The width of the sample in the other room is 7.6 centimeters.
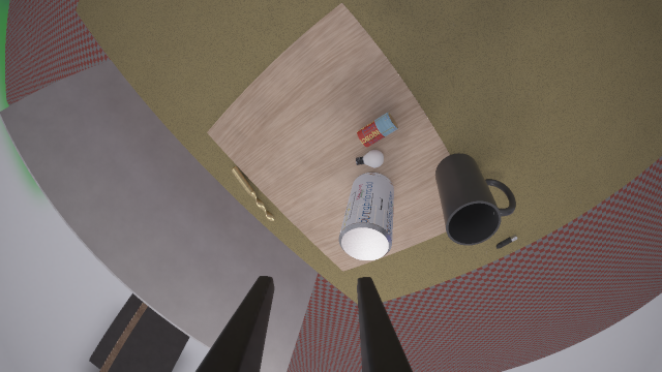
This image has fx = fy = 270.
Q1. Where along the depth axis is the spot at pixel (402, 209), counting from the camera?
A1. It's about 42.3 centimeters away.

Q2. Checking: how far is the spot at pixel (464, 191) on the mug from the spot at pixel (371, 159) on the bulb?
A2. 13.4 centimeters

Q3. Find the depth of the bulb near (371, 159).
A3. The depth is 35.9 centimeters.

